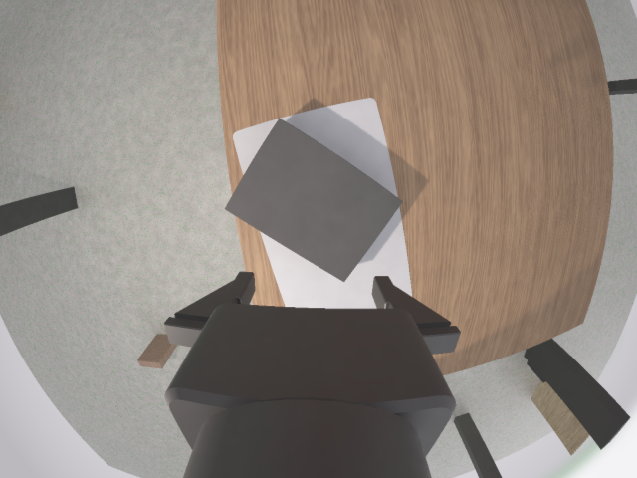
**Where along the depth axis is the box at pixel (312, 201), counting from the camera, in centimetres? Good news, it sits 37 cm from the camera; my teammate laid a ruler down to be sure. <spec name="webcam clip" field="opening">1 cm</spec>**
37

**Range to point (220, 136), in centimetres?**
114.1

